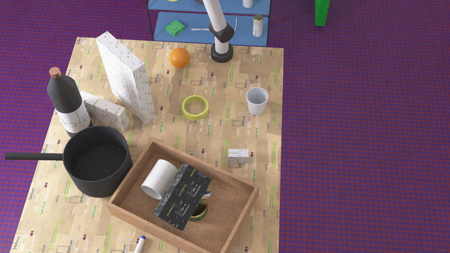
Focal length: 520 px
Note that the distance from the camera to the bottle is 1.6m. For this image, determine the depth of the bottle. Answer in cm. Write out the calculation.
Distance from the camera = 160.0 cm (as stated)
So the depth is 160.0 cm.
